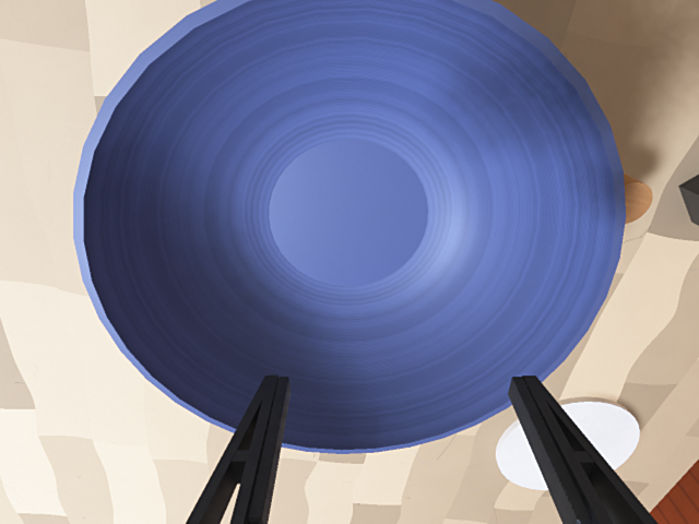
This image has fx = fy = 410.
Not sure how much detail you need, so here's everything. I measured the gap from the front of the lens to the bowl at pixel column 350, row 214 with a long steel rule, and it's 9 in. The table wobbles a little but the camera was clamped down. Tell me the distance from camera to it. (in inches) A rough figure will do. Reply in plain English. 9 in.
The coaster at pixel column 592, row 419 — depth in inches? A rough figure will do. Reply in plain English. 13 in from the camera.
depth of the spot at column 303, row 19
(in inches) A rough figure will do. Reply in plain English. Depth: 5 in.
